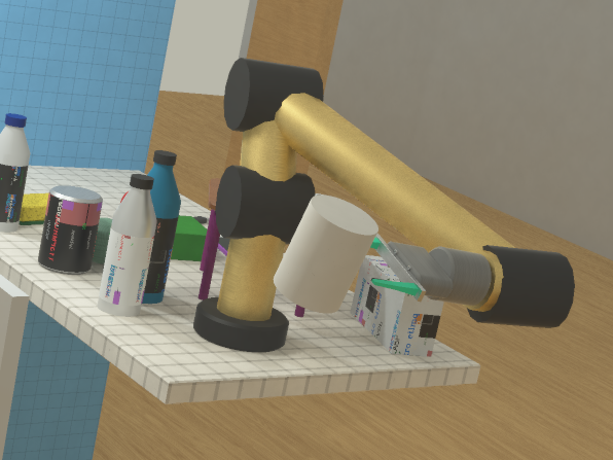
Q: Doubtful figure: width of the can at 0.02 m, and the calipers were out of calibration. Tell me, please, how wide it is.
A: 0.07 m
